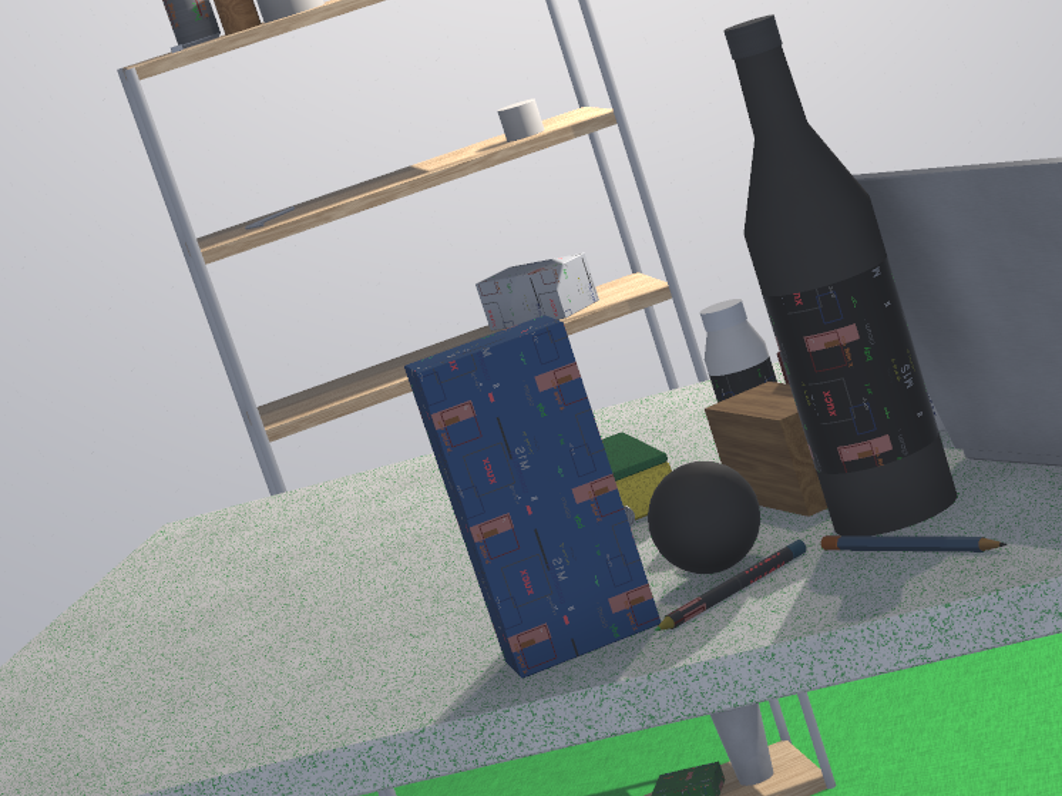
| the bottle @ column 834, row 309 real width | 0.07 metres |
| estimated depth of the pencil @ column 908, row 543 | 1.43 metres |
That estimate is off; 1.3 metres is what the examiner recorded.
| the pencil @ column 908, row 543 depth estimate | 1.3 metres |
